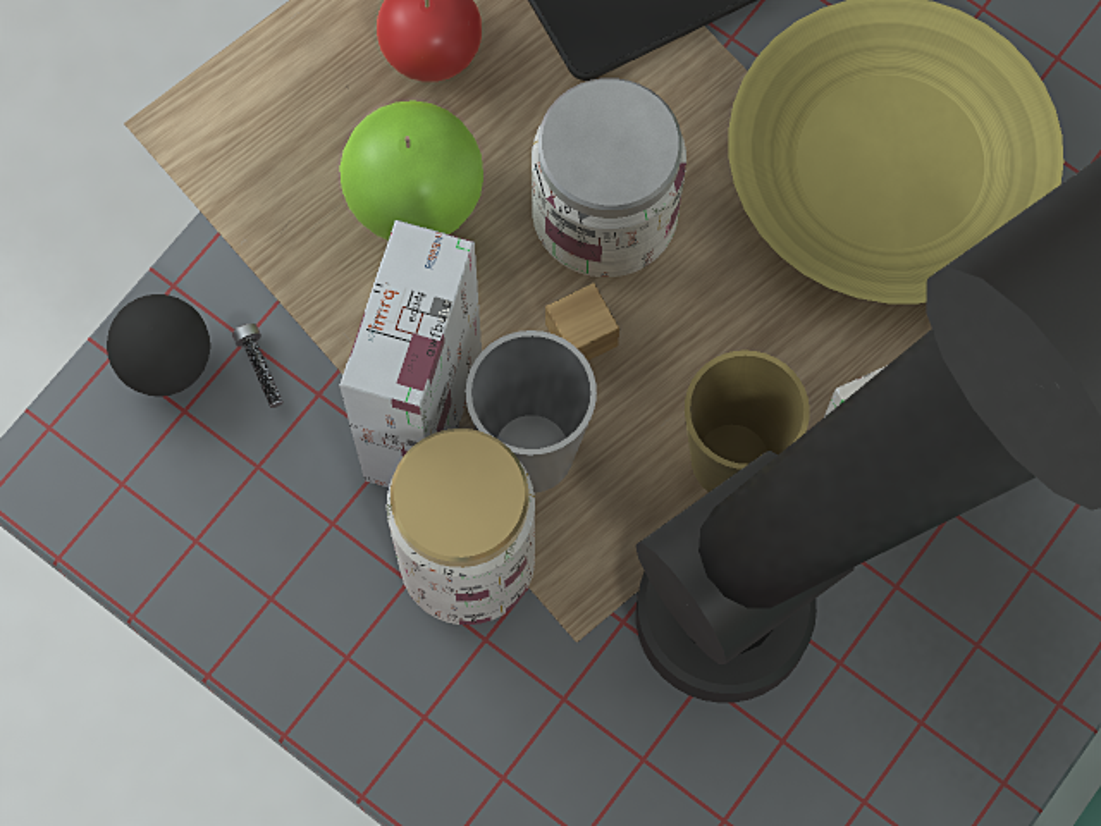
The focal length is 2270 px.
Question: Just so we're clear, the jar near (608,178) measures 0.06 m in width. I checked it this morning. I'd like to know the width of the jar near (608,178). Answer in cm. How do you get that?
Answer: Physical span ≈ 6.0 cm (from the question)
So the width is 6.0 cm.
